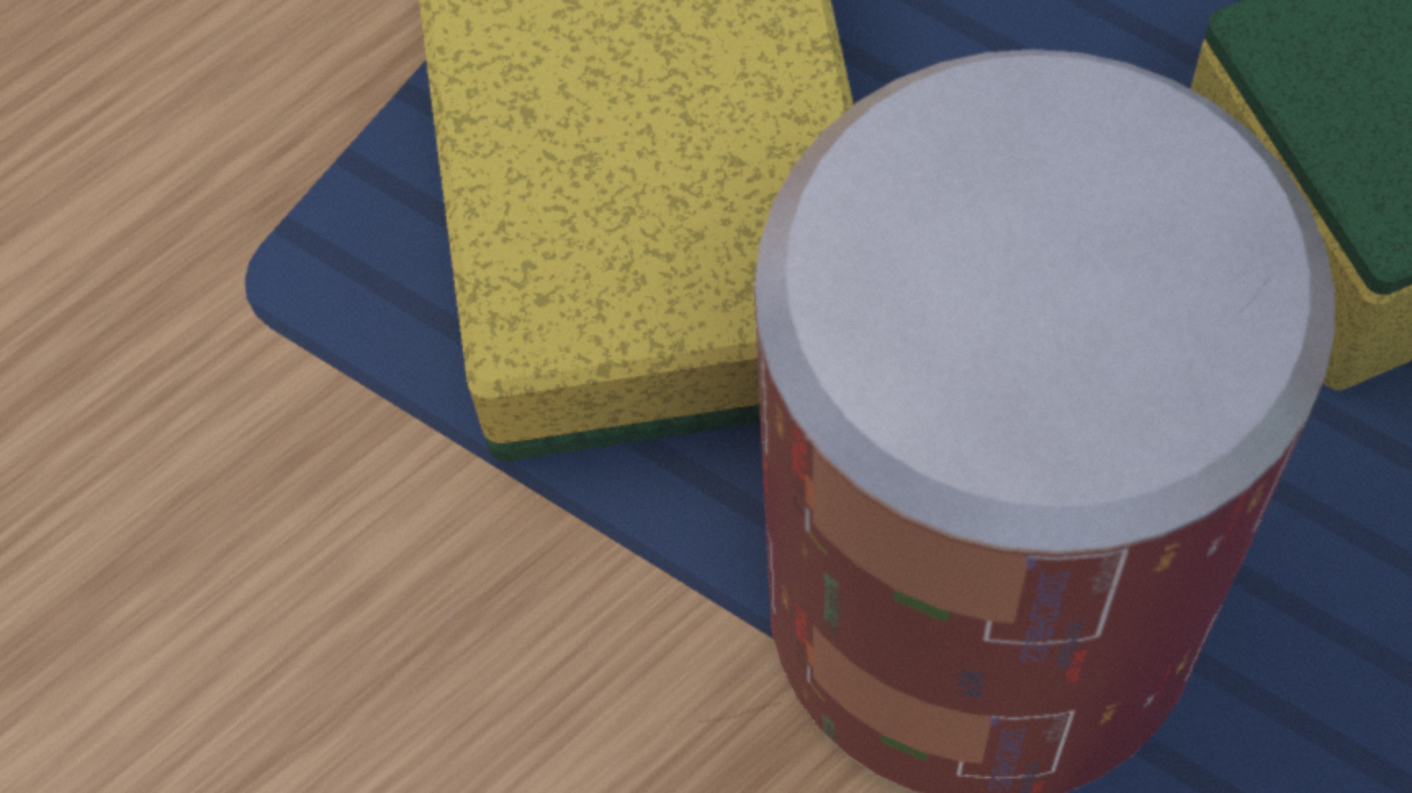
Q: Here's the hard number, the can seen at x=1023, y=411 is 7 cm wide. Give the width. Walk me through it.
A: Real span ≈ 7.0 cm, as given
So the width is 7.0 cm.
